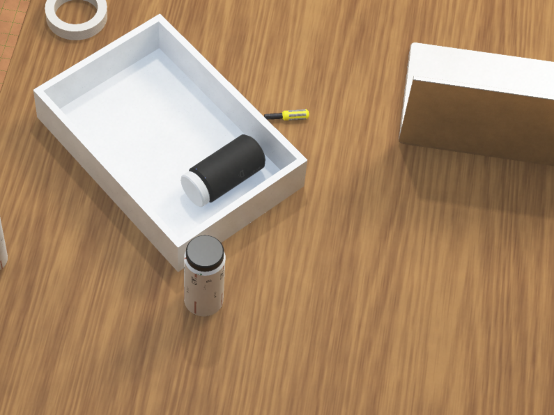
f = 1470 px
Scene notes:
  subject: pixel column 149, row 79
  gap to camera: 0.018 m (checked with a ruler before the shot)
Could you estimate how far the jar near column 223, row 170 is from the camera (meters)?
2.32 m
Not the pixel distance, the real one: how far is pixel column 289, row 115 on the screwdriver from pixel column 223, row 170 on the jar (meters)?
0.19 m
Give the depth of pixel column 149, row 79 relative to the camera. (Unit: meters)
It looks closer to 2.48 m, so I'd double-check that 0.018 m.
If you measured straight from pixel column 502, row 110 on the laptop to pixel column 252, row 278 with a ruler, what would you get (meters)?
0.47 m
